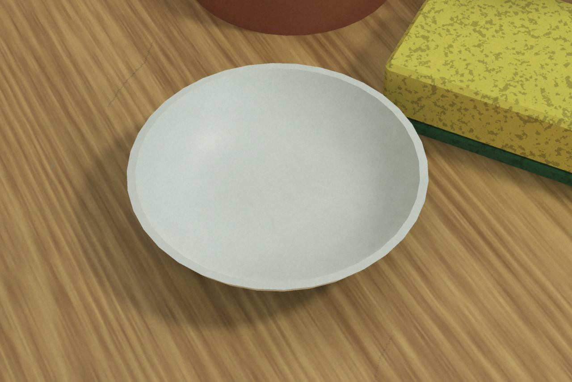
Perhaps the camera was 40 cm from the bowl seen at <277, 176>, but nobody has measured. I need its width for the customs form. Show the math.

Distance ~ 37.2 cm
Edges: (127, 172), (428, 181)
Apparent size = sqrt((428 - 127)**2 + (181 - 172)**2) = 301 px
Focal length ~ 1060 px
Real size = distance * apparent size / focal length = 37.2 * 301 / 1060 = 10.6 cm
